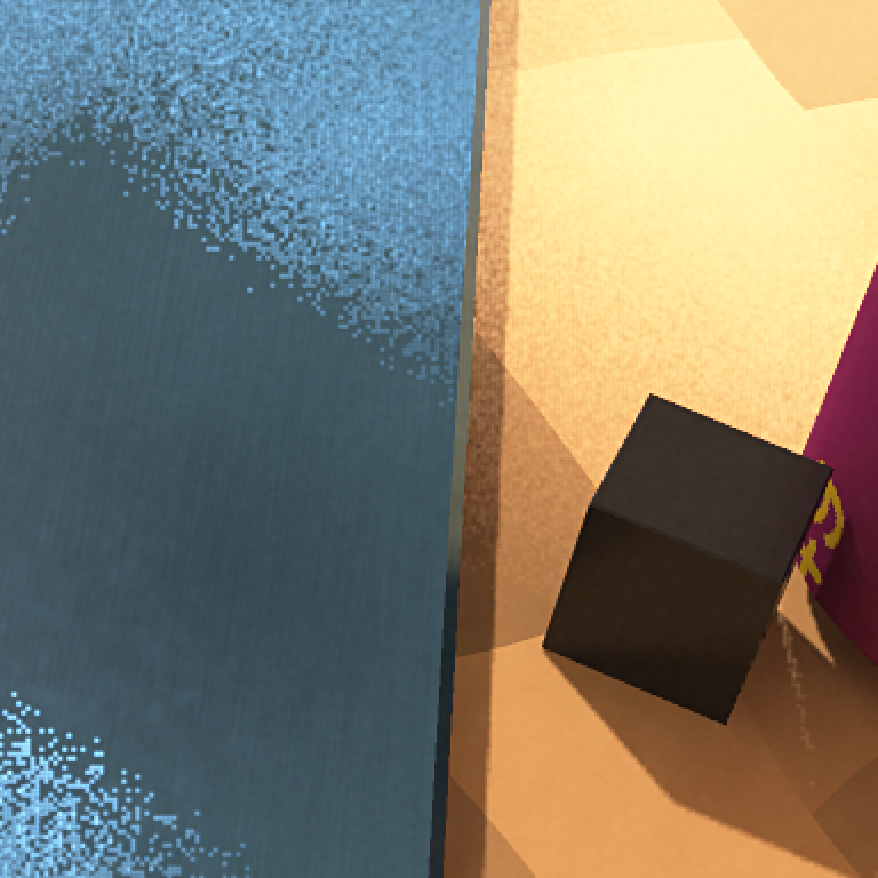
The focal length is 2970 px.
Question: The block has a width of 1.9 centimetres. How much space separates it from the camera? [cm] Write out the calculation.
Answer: Actual size = 1.9 cm (from the question)
Edges: (586, 517), (781, 597)
Apparent size = sqrt((781 - 586)**2 + (597 - 517)**2) = 211 px
Distance from the camera = focal length * actual size / apparent size = 2970 * 1.9 / 211 = 26.7 cm
